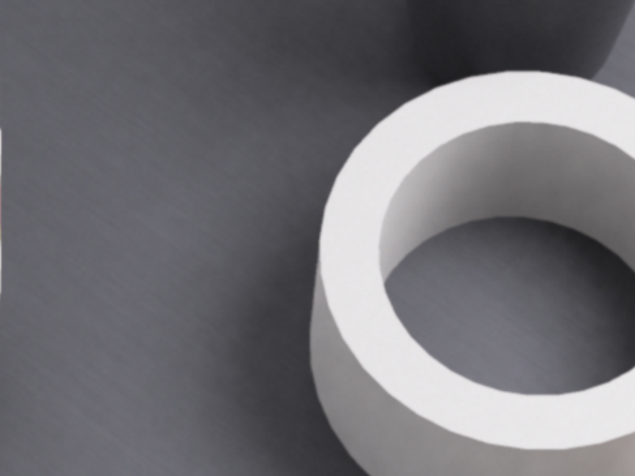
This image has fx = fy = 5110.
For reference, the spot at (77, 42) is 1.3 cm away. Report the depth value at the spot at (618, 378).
Around 1.22 metres.
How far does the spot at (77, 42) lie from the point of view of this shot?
Roughly 1.31 metres. The 1.3 cm figure must have the wrong number or unit.
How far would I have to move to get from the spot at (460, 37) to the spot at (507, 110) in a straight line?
Around 0.03 metres.
